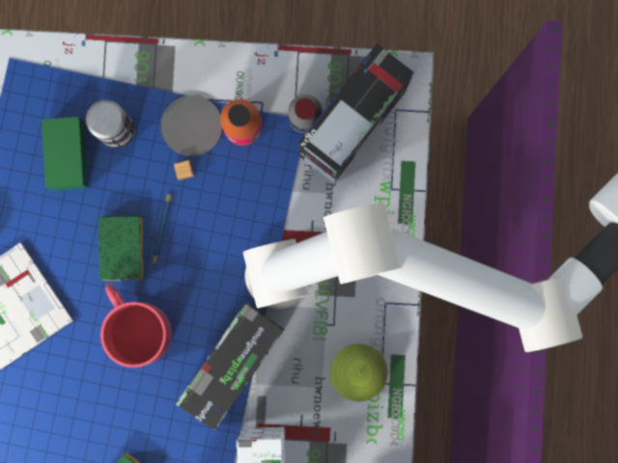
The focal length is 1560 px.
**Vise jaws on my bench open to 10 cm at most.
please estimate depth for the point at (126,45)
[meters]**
About 2.27 meters from the camera.

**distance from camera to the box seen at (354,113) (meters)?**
2.07 meters or so.

